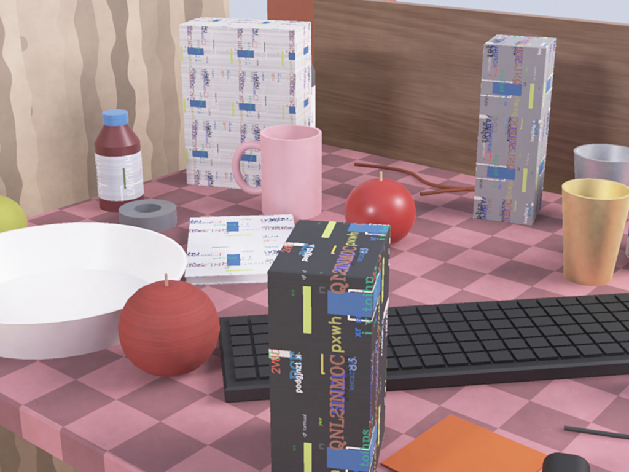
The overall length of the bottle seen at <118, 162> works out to 11.6 cm.
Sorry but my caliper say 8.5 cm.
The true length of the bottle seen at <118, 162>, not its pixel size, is 8.5 cm.
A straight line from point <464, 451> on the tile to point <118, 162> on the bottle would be 45.7 cm long.
